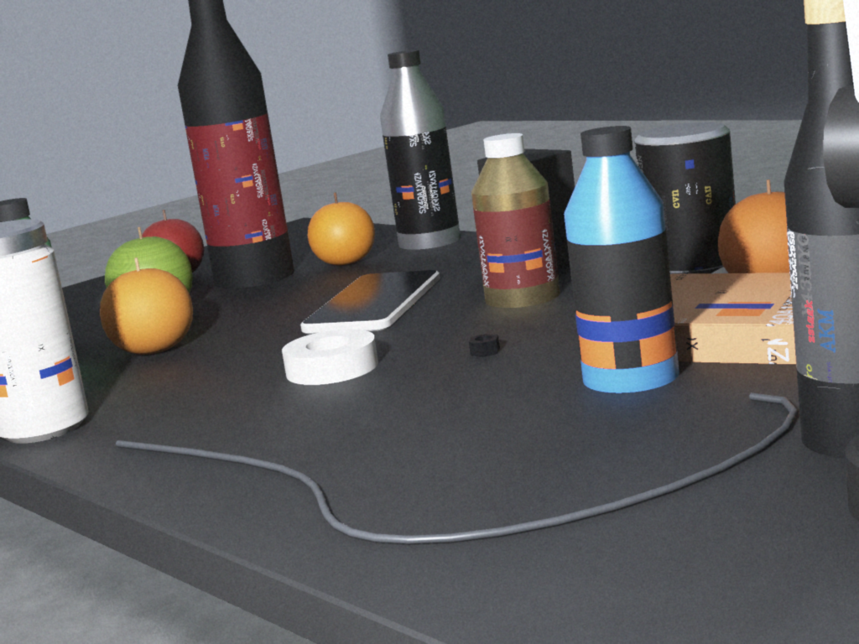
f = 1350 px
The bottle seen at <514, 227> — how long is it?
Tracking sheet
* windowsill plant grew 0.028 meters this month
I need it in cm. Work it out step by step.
Distance from the camera: about 102.8 cm
Endpoints: (502, 134), (524, 306)
Apparent size = sqrt((524 - 502)^2 + (306 - 134)^2) = 173 px
Real size = distance from the camera * apparent size / focal length = 102.8 * 173 / 1350 = 13.2 cm
